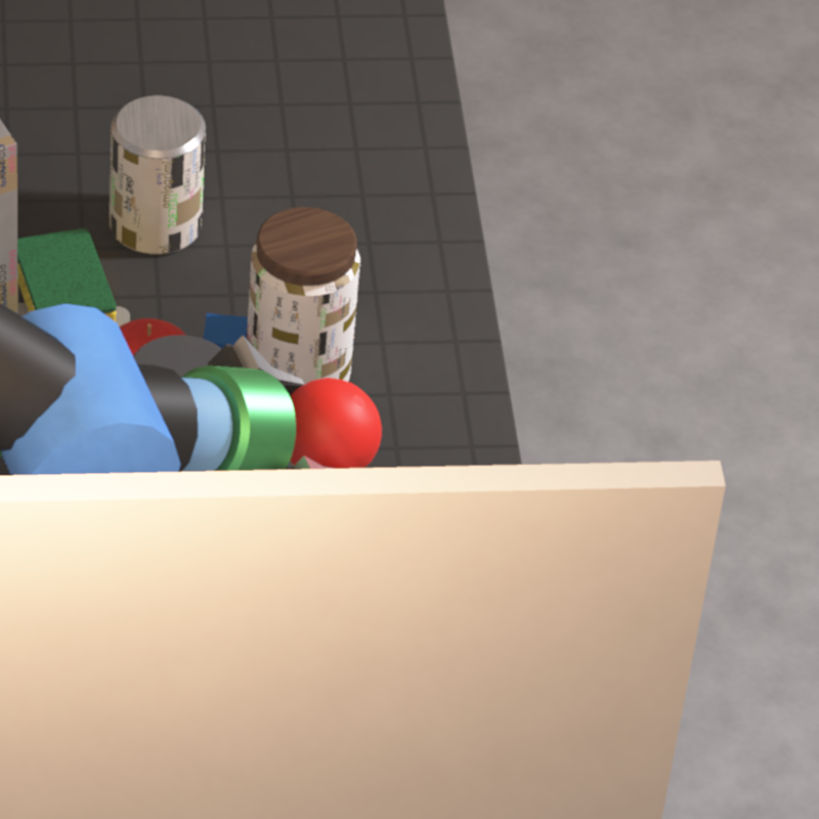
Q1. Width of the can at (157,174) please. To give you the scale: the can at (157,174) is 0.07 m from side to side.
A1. 0.07 m

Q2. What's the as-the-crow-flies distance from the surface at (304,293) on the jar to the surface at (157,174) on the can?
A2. I get 0.2 m.

